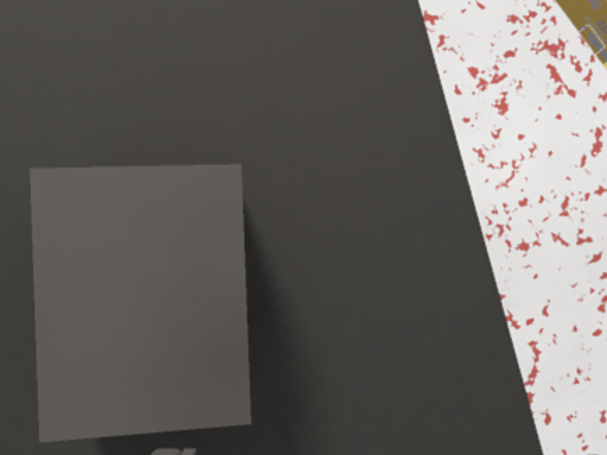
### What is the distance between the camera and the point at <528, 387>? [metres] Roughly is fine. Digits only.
0.32

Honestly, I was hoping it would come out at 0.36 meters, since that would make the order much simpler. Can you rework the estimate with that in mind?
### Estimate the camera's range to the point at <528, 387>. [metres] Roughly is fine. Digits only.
0.32

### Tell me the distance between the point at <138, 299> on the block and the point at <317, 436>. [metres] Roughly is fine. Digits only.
0.11

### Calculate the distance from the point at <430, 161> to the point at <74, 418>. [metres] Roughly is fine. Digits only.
0.17

